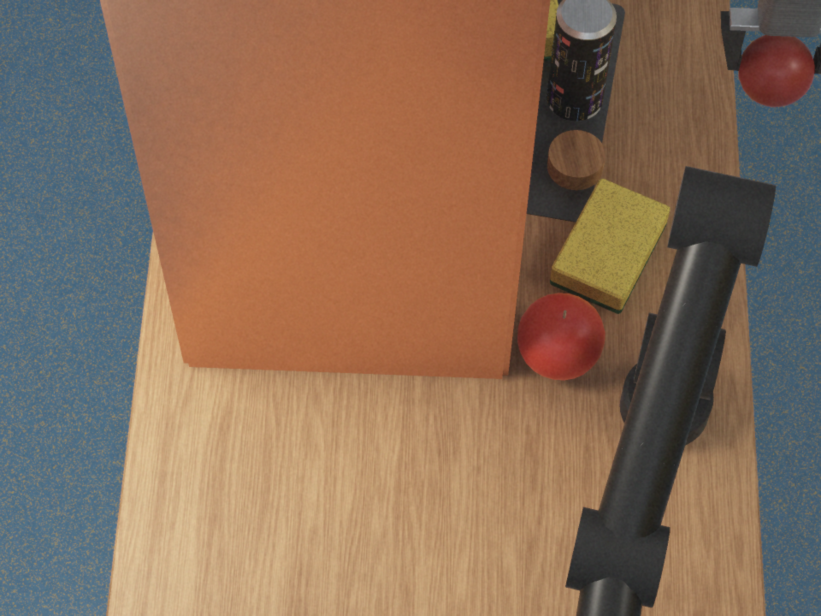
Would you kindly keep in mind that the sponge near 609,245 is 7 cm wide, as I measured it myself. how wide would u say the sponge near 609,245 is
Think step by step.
Actual size ≈ 7.0 cm (given)
So the width is 7.0 cm.
